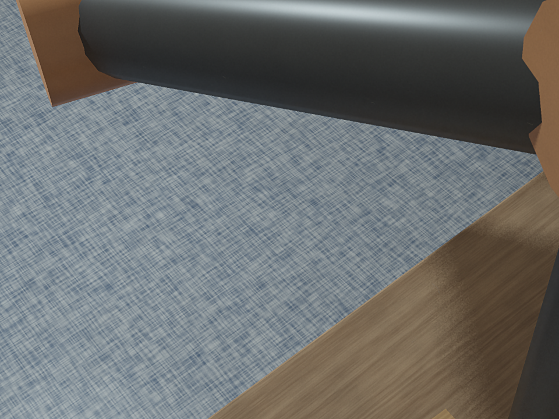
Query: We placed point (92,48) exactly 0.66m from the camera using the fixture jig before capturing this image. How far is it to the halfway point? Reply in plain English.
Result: Going by the figure you gave, it's 0.33m.
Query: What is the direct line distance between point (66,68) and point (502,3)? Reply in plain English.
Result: A string stretched from point (66,68) to point (502,3) would measure 0.38m.
